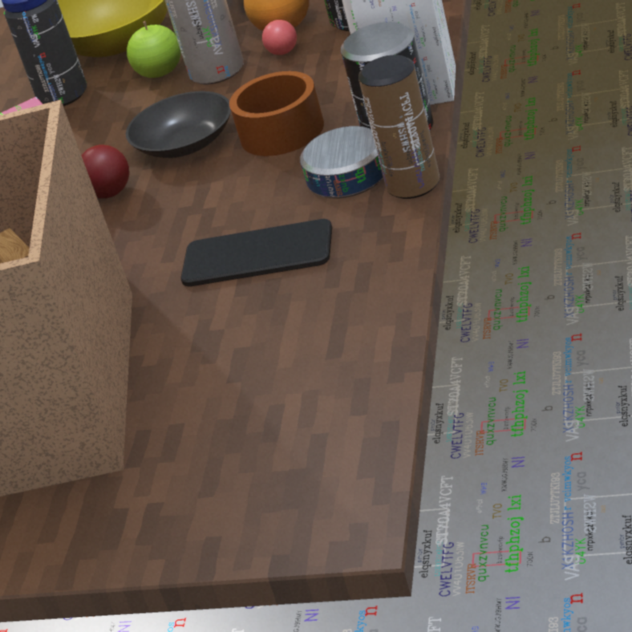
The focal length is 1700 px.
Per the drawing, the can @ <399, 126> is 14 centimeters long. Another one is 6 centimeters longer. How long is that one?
That comes to 20 centimeters.
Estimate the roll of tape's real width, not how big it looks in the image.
9 centimeters wide.
